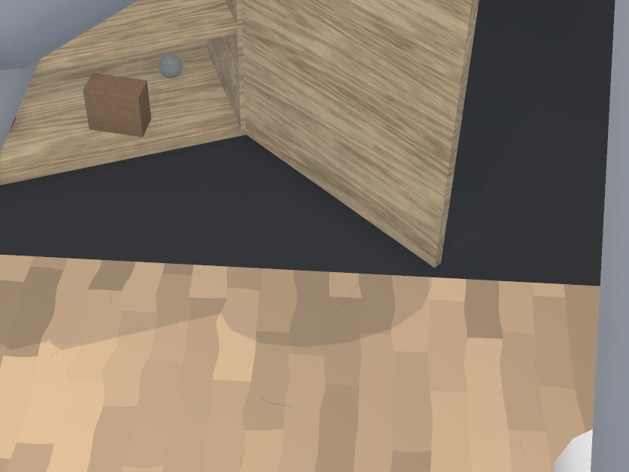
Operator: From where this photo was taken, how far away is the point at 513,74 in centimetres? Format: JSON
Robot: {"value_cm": 200.7}
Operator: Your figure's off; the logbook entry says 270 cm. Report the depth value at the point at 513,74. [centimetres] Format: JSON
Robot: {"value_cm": 270}
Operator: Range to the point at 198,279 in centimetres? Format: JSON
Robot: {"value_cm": 102.4}
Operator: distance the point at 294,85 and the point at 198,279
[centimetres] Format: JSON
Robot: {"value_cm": 131.8}
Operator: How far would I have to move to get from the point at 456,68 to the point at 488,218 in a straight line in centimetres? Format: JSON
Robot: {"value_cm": 52.4}
